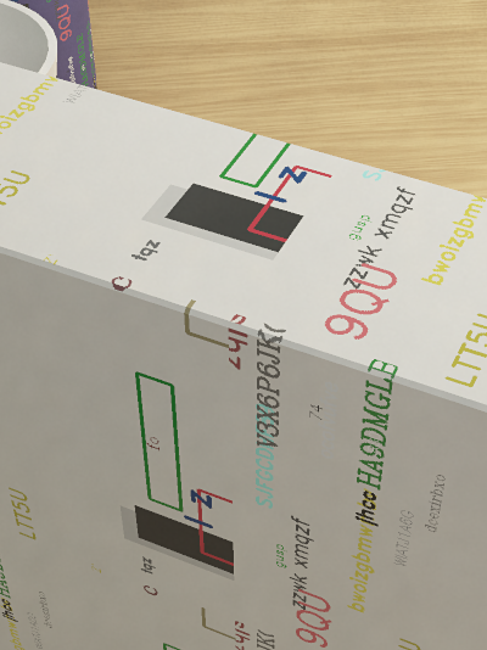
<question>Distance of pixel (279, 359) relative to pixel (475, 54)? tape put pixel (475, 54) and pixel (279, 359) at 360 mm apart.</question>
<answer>I get 360 mm.</answer>
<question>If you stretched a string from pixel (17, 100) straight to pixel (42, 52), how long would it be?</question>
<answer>I get 178 mm.</answer>
